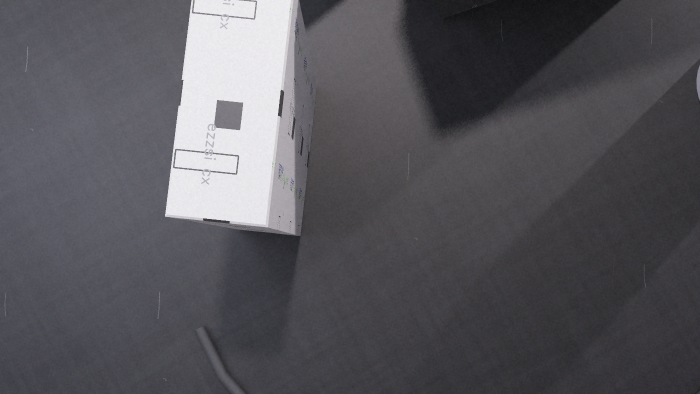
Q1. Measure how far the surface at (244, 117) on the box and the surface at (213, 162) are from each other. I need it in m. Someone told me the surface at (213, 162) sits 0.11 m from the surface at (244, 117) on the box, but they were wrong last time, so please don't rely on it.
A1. 0.019

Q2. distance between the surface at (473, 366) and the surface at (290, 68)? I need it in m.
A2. 0.222

